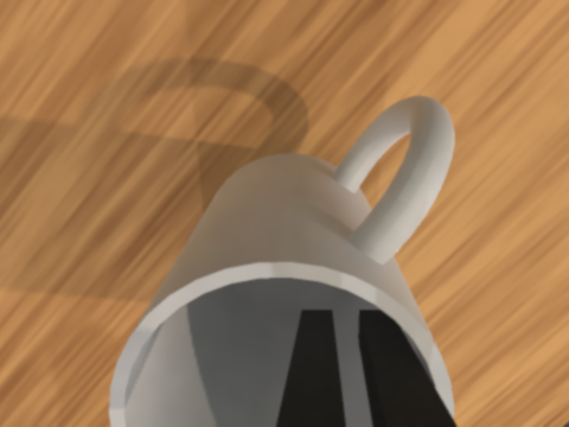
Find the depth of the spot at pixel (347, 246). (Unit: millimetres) 114 millimetres.
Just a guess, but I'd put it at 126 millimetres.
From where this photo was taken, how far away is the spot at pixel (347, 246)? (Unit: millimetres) 114 millimetres.
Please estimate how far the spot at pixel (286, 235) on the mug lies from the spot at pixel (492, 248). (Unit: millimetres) 134 millimetres.
